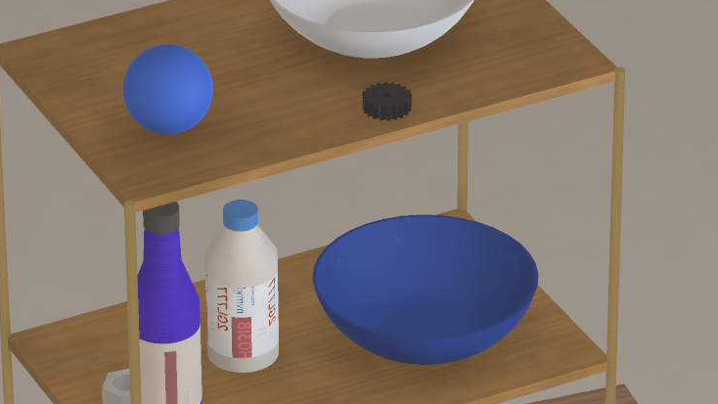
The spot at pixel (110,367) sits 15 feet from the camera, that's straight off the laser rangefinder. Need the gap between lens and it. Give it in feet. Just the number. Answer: 15
